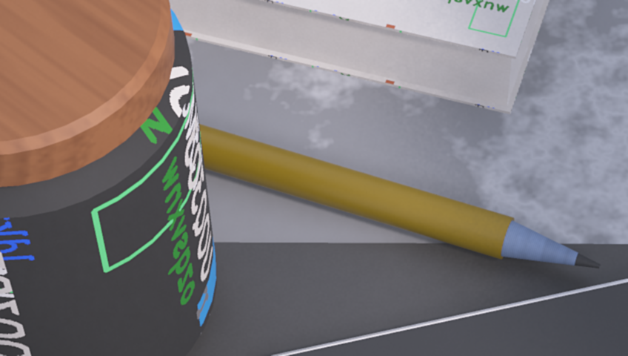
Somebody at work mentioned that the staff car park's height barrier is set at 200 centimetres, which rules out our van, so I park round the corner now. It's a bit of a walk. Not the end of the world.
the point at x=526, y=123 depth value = 51.6 centimetres.
